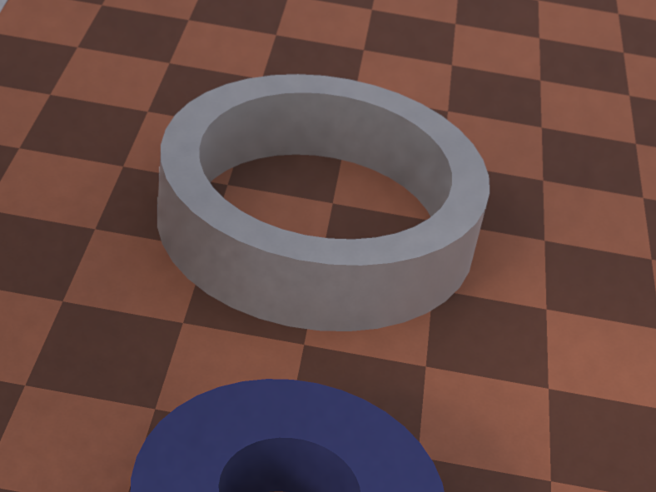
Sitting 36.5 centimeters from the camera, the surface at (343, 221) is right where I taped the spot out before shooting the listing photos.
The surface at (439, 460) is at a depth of 29.6 centimeters.
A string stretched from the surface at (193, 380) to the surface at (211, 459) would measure 4.5 centimeters.
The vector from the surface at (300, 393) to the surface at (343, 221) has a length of 9.3 centimeters.
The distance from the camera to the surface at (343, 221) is 36.5 centimeters.
